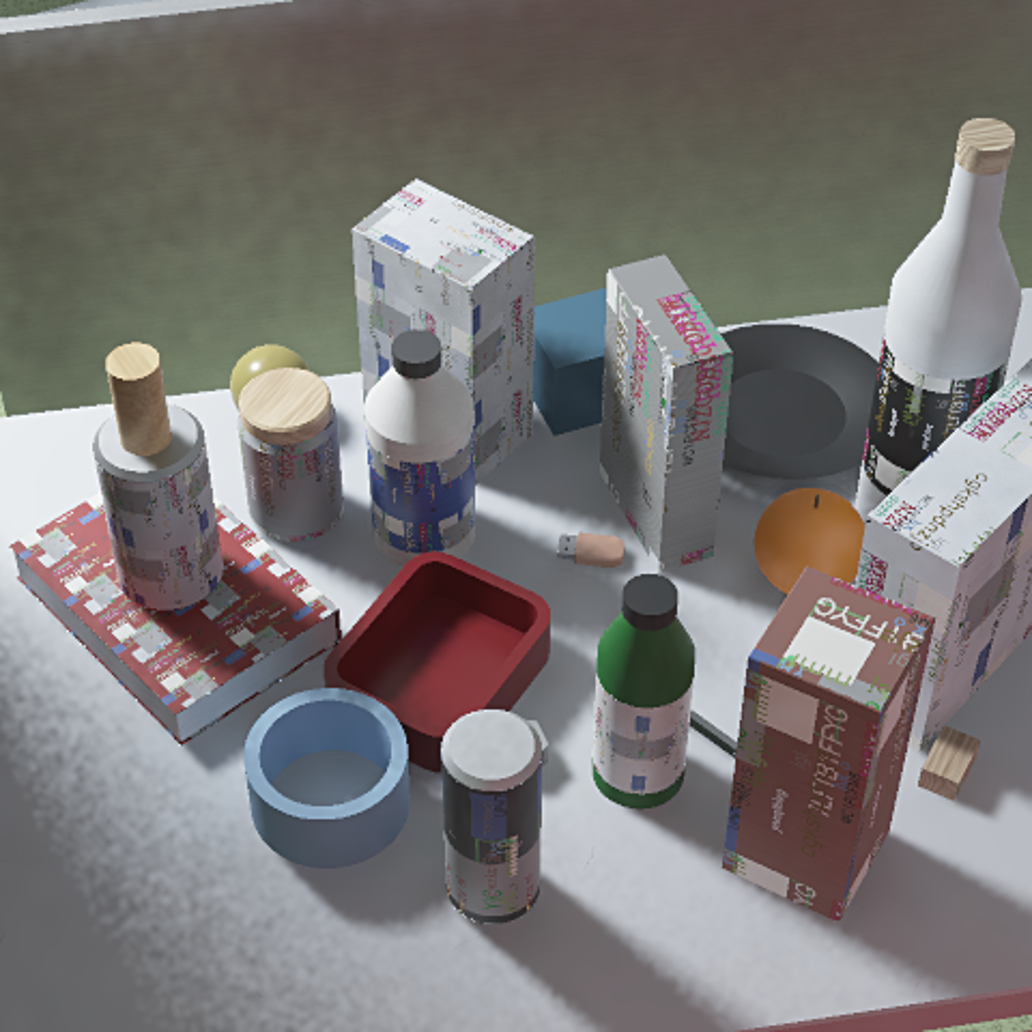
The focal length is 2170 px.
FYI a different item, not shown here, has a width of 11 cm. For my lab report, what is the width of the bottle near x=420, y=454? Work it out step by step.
Distance ≈ 133.6 cm
Opposite edges: (369, 449), (474, 443)
Size in pixels = √((474 − 369)² + (449 − 443)²) = 105 px
Physical size = distance × size in pixels / focal length = 133.6 × 105 / 2170 = 6.5 cm
